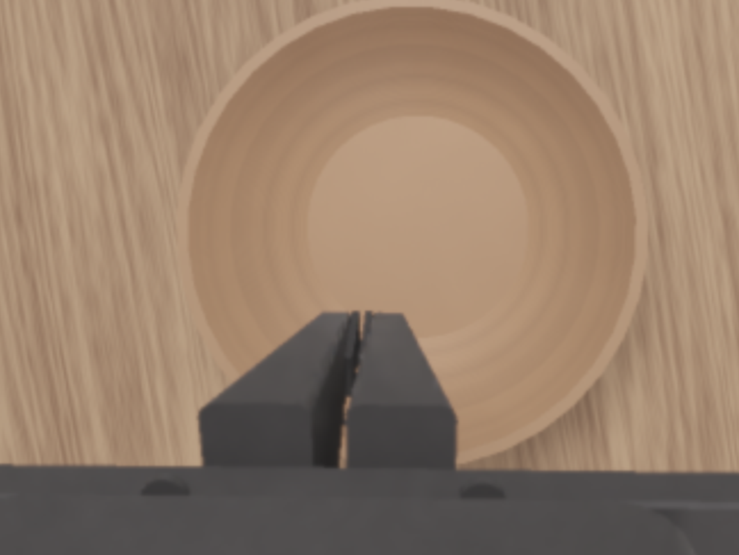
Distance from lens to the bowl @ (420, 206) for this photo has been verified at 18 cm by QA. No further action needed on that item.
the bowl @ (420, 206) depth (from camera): 18 cm
